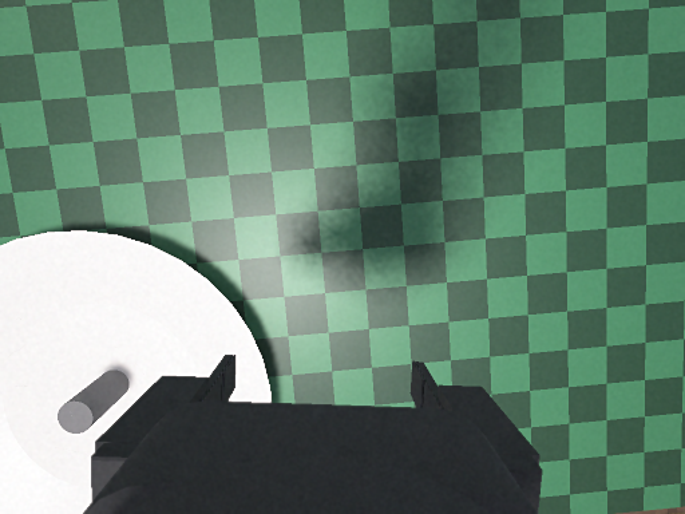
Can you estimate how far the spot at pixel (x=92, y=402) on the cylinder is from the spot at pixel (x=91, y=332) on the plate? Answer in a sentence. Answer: A straight line from the spot at pixel (x=91, y=332) on the plate to the spot at pixel (x=92, y=402) on the cylinder would be 5.8 cm long.
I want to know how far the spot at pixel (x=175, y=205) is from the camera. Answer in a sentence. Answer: The distance between the lens and the spot at pixel (x=175, y=205) is 30.7 cm.
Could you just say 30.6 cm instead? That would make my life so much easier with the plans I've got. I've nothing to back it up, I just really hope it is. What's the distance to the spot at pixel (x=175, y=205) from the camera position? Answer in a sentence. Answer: Measured from the camera, the spot at pixel (x=175, y=205) is 30.7 cm away.
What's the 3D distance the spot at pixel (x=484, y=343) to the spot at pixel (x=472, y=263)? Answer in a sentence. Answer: In the real scene, the spot at pixel (x=484, y=343) and the spot at pixel (x=472, y=263) are separated by 6.2 cm, point to point.
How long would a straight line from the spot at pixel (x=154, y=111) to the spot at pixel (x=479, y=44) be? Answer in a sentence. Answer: A straight line from the spot at pixel (x=154, y=111) to the spot at pixel (x=479, y=44) would be 22.7 cm long.
